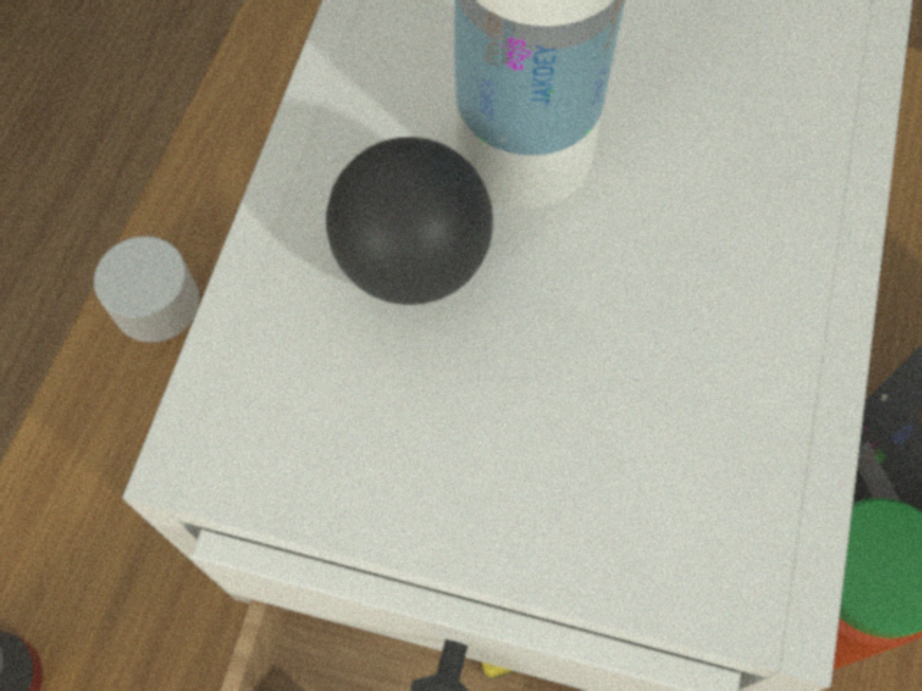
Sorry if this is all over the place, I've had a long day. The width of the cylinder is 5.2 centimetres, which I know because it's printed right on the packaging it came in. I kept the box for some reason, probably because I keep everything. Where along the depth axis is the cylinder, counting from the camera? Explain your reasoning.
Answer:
Physical size ≈ 5.2 cm (as stated)
Edge pixels: (107, 309), (187, 269)
Apparent size = √((187 − 107)² + (309 − 269)²) = 89 px
Focal length ≈ 1050 px
Depth = focal length × physical size ÷ apparent size = 1050 × 5.2 ÷ 89 = 61.3 cm
